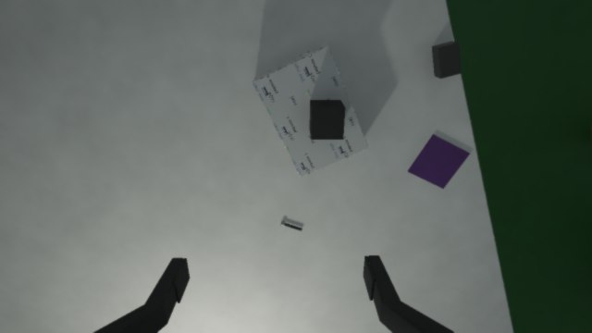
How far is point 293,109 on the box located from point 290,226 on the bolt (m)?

0.217 m

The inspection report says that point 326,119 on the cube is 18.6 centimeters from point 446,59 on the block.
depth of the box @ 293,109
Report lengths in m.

0.453 m

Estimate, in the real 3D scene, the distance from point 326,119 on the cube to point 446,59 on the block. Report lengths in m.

0.186 m

